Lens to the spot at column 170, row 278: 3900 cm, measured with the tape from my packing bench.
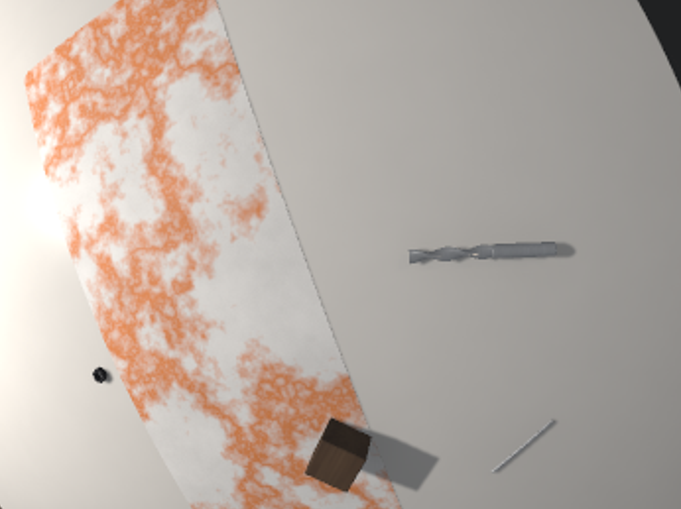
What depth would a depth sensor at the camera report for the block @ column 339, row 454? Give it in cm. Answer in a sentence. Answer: Its depth is about 31 cm.
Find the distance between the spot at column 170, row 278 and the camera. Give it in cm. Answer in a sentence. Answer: 3900 cm can't be right. It looks like about 35.4 cm.
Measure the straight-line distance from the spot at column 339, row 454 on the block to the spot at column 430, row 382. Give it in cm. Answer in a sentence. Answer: I get 8.8 cm.
